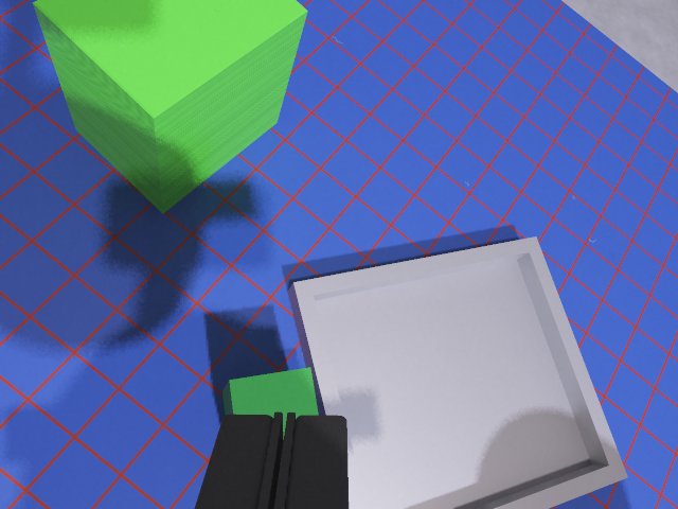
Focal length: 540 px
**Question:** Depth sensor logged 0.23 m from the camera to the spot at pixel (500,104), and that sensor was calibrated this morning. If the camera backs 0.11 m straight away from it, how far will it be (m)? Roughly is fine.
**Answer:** 0.34 m

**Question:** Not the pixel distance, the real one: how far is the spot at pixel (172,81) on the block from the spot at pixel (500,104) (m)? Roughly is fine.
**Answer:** 0.15 m

